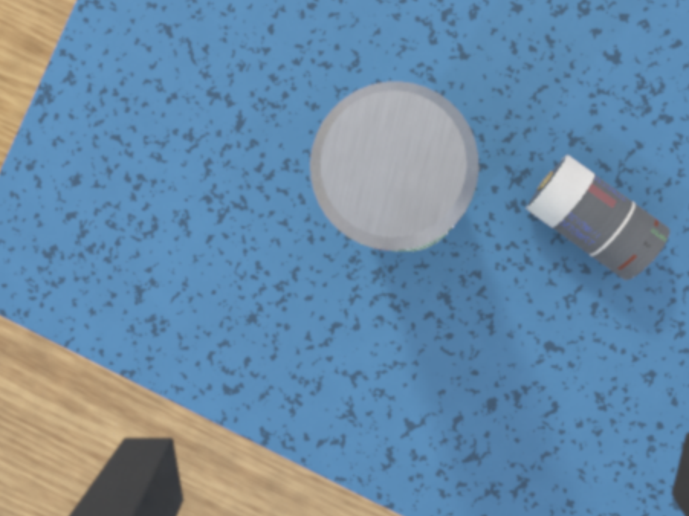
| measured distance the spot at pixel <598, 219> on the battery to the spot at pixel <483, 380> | 104 mm |
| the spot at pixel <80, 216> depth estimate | 337 mm |
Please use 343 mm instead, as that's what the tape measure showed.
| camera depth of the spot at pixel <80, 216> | 343 mm |
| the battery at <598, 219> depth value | 269 mm |
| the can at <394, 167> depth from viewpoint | 180 mm |
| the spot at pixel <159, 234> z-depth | 336 mm |
